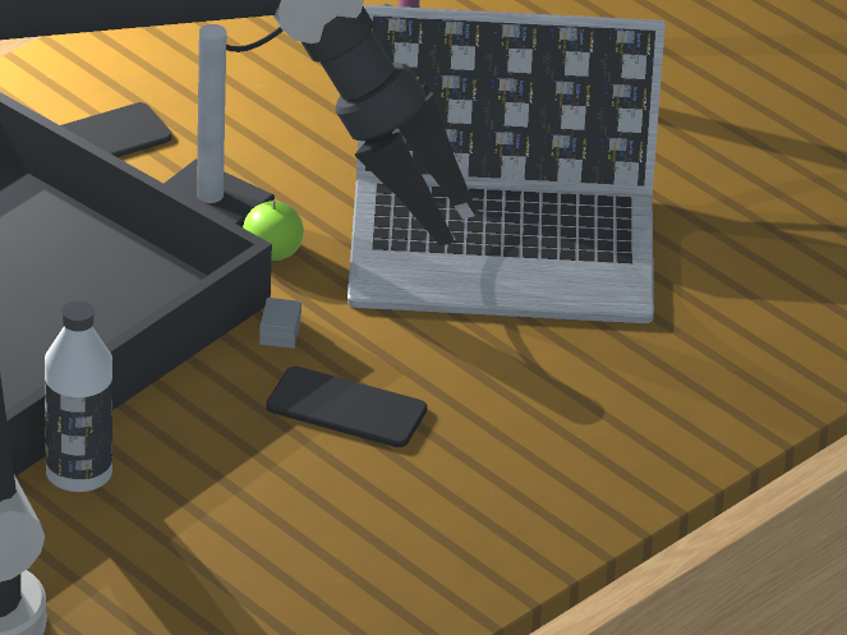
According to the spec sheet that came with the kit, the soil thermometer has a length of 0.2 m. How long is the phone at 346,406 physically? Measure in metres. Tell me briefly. That's around 0.15 m.
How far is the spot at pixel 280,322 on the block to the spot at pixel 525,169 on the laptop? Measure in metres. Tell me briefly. I get 0.36 m.
